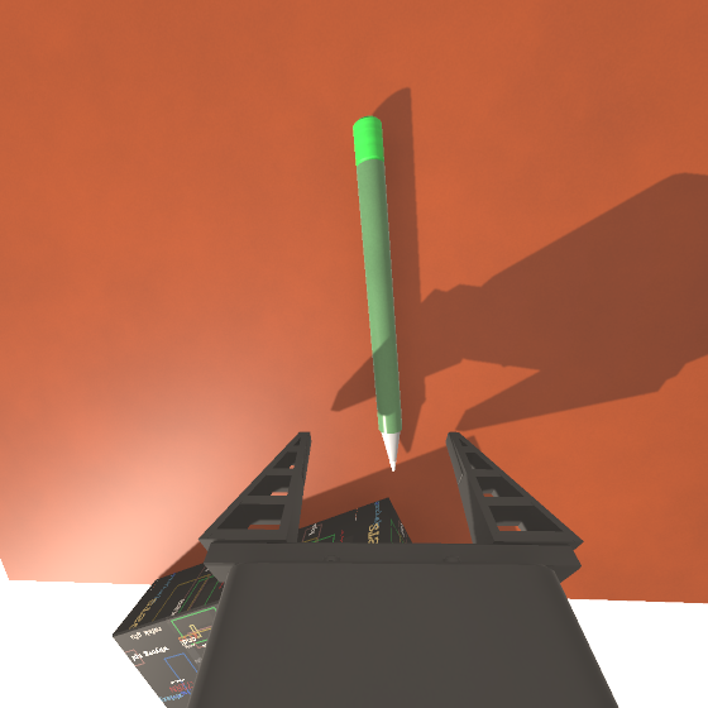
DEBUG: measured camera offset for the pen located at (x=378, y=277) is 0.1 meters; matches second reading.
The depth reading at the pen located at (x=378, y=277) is 0.1 meters.
